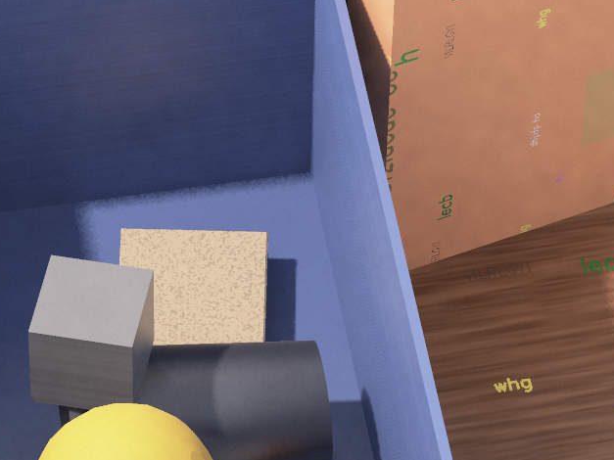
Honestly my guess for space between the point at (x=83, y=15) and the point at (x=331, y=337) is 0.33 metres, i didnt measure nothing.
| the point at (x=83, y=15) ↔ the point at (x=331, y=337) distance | 0.18 metres. |
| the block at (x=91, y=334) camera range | 1.78 metres. |
